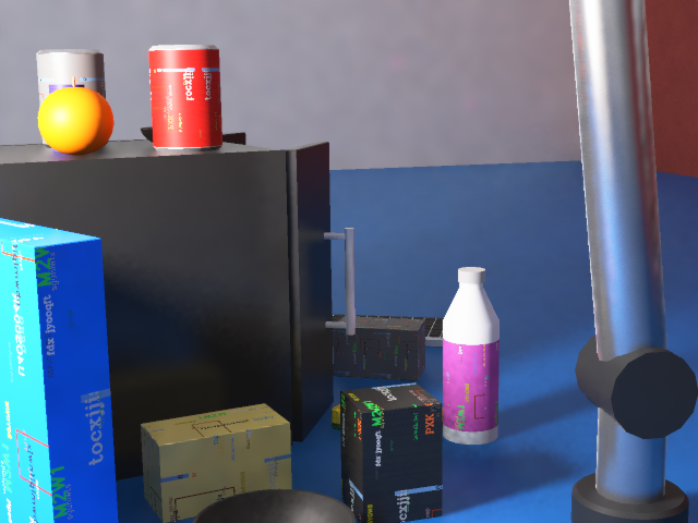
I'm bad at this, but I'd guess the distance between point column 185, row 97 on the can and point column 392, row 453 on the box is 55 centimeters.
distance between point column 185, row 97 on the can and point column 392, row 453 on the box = 42.3 centimeters
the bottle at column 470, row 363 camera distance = 108 centimeters
